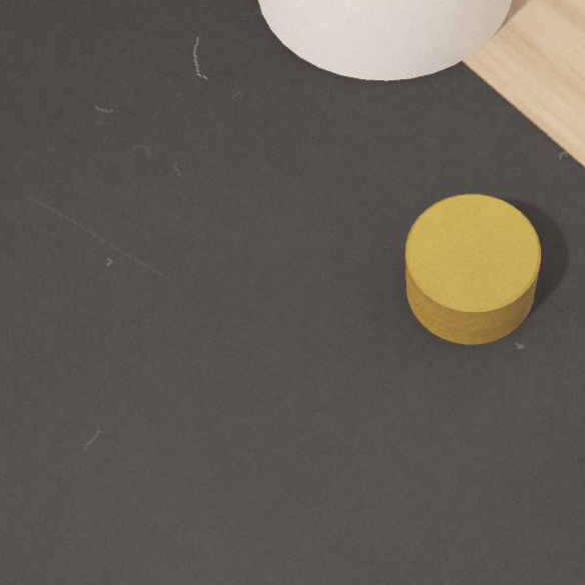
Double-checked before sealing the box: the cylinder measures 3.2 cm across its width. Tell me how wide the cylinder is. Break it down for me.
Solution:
Physical size = 3.2 cm (your figure)
No estimate is needed, so the answer is 3.2 cm.
